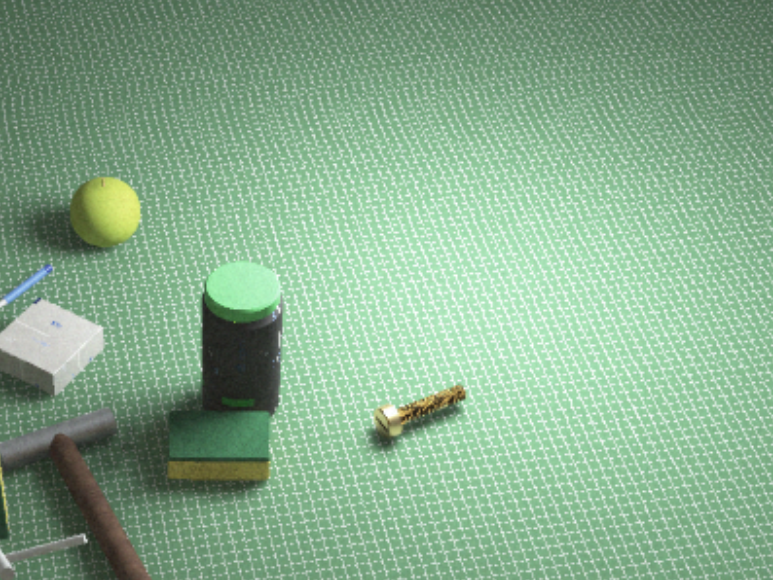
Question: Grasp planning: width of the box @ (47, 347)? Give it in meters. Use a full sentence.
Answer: Width-wise, the box @ (47, 347) comes in at 0.08m.

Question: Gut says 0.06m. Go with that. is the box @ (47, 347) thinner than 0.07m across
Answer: no

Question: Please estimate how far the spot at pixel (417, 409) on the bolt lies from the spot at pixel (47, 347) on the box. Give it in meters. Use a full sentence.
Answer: The segment joining the spot at pixel (417, 409) on the bolt and the spot at pixel (47, 347) on the box has a length of 0.36m.

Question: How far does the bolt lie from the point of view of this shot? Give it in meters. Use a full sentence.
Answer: The camera sees the bolt at a depth of 1.53m.

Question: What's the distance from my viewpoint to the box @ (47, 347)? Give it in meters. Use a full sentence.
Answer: Measured from the camera, the box @ (47, 347) is 1.58m away.

